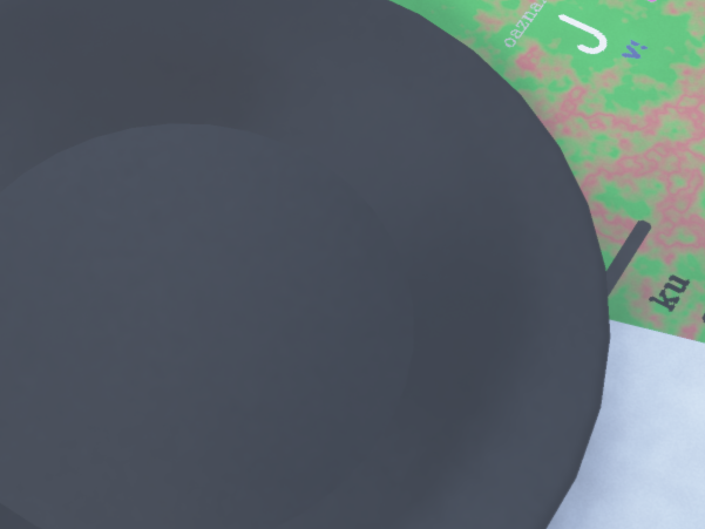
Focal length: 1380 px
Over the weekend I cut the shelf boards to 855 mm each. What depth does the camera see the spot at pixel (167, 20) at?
444 mm

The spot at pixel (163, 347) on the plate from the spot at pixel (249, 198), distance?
57 mm

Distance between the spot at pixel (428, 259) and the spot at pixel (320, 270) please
32 mm

